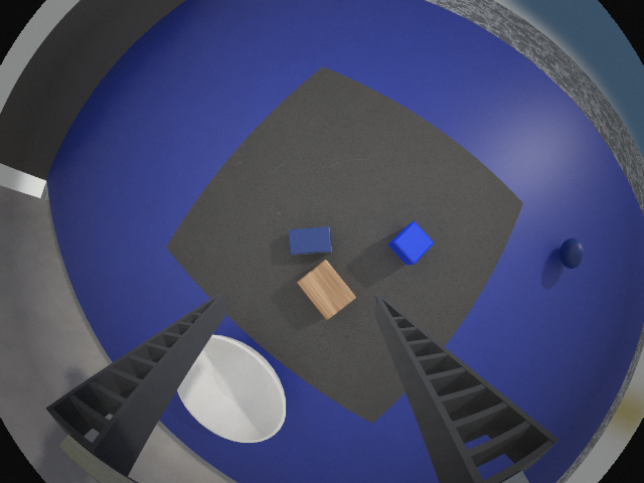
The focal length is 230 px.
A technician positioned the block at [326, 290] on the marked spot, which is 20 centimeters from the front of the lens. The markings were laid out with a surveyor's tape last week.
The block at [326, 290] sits 20 centimeters from the camera.
